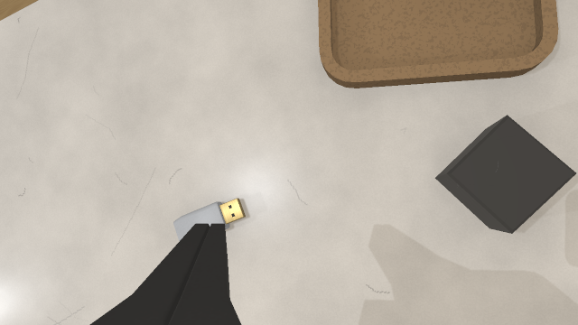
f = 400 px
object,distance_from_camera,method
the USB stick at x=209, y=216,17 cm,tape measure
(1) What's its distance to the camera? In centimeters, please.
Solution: 17 cm
